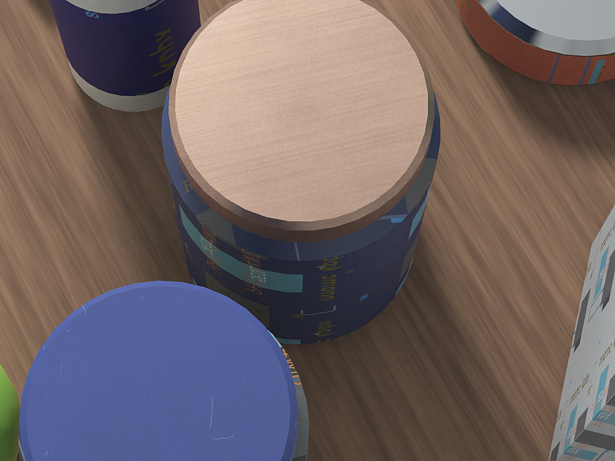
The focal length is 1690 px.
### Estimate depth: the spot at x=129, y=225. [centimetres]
~59.8 cm

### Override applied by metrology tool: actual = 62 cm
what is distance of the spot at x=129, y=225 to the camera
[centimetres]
62 cm

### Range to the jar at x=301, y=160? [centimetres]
~49.1 cm

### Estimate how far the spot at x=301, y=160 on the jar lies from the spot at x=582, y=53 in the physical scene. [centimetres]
~16 cm

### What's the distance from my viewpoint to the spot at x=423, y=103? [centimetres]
~49.7 cm

